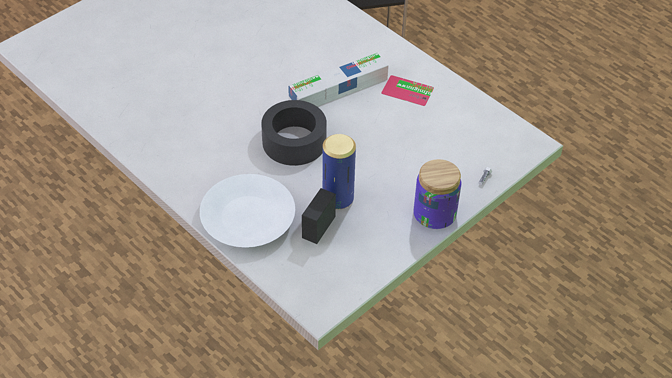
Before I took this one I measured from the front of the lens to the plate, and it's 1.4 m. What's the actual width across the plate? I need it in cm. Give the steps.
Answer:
Distance = 140.0 cm, as given
Edge pixels: (199, 210), (294, 210)
Apparent size = 294 − 199 = 95 px
Focal length ≈ 1060 px
Actual size = distance × apparent size / focal length = 140.0 × 95 / 1060 = 12.5 cm
